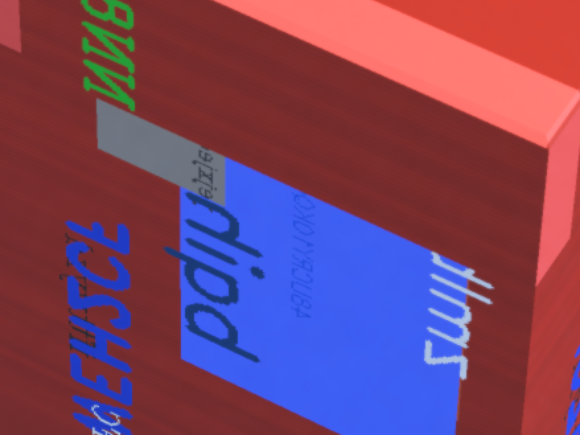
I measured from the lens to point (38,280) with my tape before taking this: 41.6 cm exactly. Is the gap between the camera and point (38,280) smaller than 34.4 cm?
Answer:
No.
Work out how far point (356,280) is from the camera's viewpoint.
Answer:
The camera is 38.9 cm from point (356,280).
